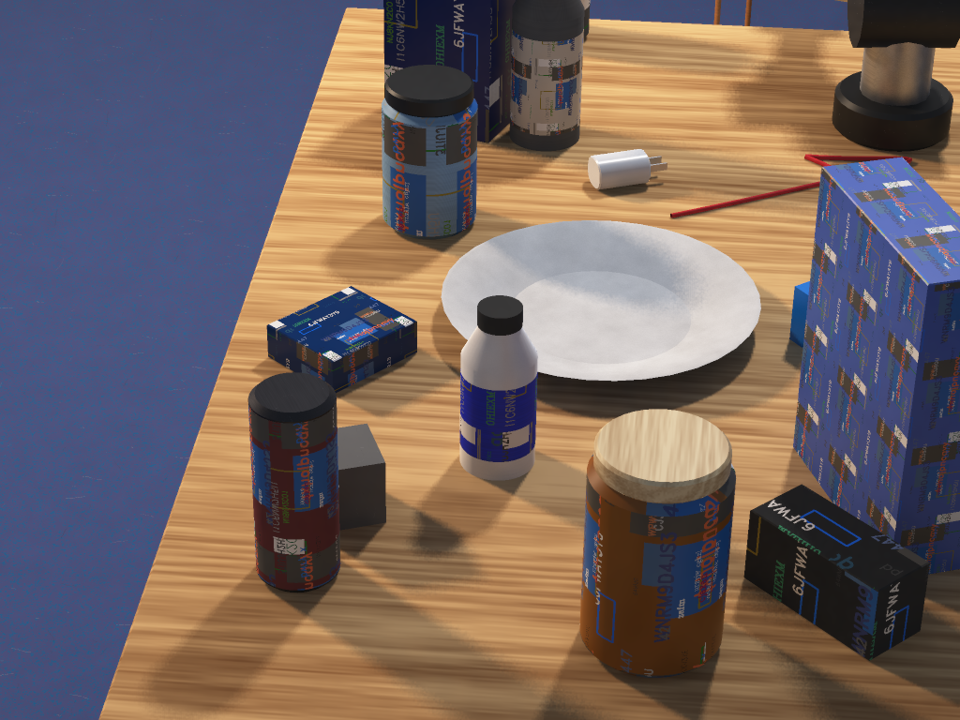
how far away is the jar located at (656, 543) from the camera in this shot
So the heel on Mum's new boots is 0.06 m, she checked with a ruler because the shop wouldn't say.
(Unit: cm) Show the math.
Actual span: about 15.9 cm
Edges: (647, 677), (666, 409)
Apparent span = sqrt((666 - 647)^2 + (677 - 409)^2) = 269 px
Focal length: about 2280 px
Depth = focal length * actual span / apparent span = 2280 * 15.9 / 269 = 134.8 cm
